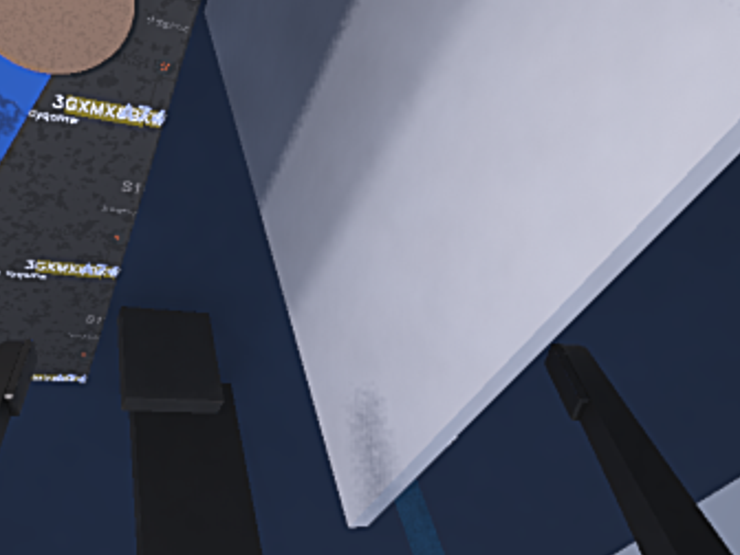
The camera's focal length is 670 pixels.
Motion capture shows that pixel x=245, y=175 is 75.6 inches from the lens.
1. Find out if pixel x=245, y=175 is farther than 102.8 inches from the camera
No.
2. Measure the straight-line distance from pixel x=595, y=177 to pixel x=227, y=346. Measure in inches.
Around 84.7 inches.
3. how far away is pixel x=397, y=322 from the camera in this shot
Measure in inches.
Around 28.1 inches.
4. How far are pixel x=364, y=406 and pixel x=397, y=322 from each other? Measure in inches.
Around 4.3 inches.
